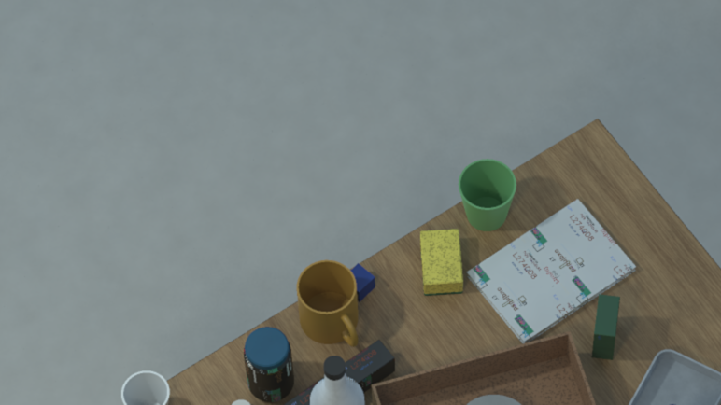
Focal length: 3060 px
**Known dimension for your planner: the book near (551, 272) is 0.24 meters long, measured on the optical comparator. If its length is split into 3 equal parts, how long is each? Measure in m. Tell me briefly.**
It works out to 0.08 meters.

